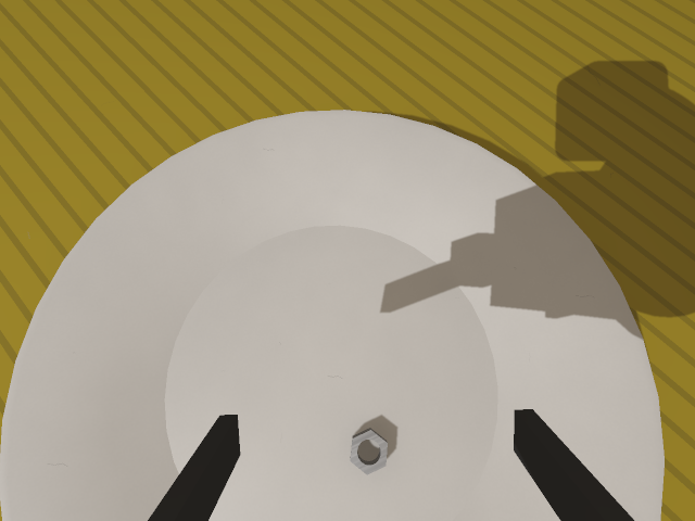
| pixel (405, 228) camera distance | 16.6 cm. |
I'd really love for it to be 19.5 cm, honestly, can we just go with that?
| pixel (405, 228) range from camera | 16.6 cm. |
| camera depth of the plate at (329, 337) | 15.4 cm. |
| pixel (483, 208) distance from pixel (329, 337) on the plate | 8.4 cm. |
